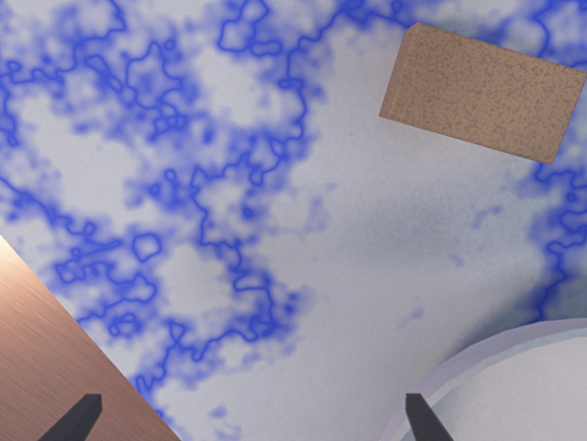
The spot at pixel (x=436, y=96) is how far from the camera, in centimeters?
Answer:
17.5
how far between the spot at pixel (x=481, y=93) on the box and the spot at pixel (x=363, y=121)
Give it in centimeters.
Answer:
4.6
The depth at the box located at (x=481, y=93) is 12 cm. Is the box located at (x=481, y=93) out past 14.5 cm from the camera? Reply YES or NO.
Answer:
NO
